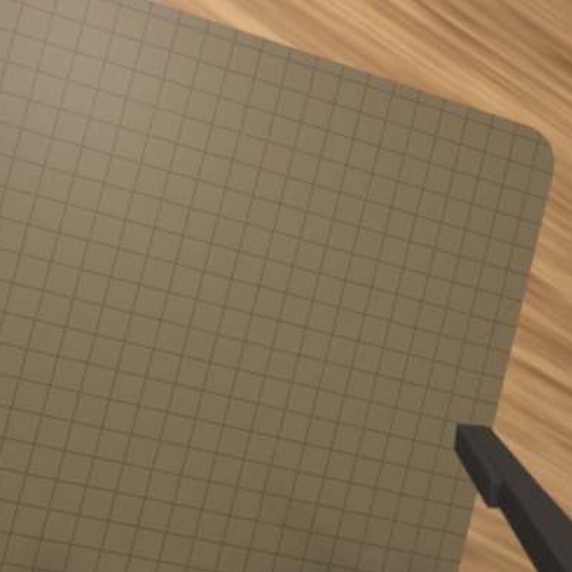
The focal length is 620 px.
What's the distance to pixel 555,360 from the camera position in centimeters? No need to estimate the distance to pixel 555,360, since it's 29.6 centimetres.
29.6 centimetres

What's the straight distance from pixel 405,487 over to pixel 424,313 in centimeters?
7.8 centimetres

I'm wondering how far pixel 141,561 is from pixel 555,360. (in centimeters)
20.6 centimetres

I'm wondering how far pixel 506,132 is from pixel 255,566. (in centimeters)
22.4 centimetres

